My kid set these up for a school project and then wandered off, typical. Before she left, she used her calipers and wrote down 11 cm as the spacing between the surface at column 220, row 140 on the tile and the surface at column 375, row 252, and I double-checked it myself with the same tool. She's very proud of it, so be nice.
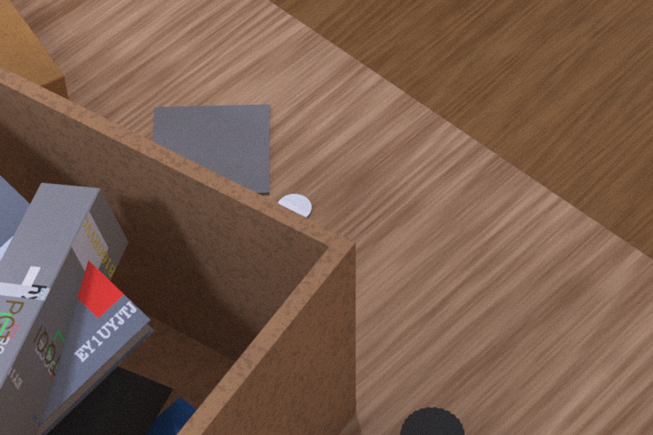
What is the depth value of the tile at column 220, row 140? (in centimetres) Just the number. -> 98
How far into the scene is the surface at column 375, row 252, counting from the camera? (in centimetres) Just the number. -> 93.4
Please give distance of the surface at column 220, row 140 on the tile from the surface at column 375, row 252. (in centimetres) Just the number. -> 11
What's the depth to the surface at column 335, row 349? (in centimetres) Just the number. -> 81
